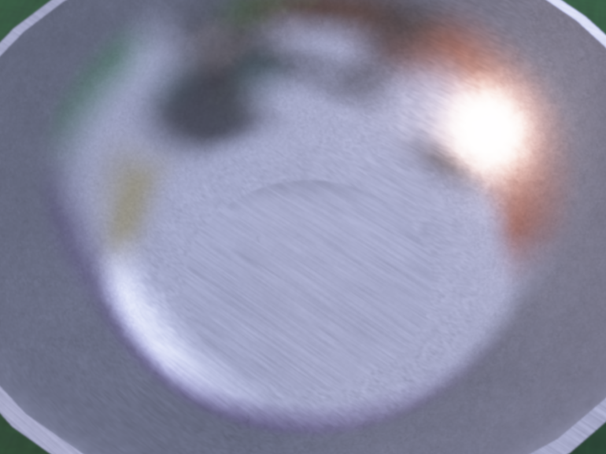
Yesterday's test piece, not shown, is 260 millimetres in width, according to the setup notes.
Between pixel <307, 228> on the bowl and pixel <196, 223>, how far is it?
approx. 32 millimetres
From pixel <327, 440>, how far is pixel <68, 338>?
approx. 67 millimetres
